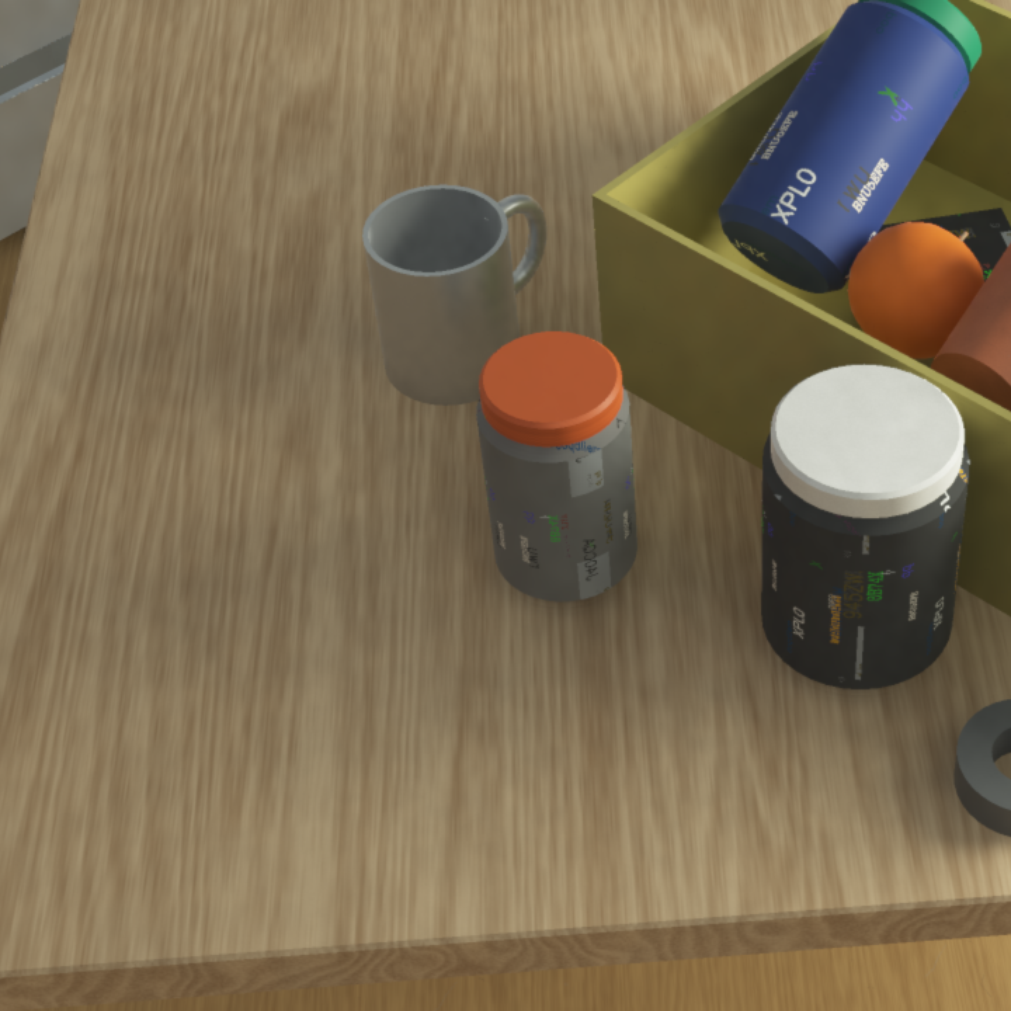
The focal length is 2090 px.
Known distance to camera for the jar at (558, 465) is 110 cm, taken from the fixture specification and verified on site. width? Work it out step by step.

Distance from the camera ≈ 110.0 cm, as given
Endpoints: (485, 475), (630, 457)
Size in pixels = √((630 − 485)² + (475 − 457)²) = 146 px
Real size = distance from the camera × size in pixels ÷ focal length = 110.0 × 146 ÷ 2090 = 7.7 cm
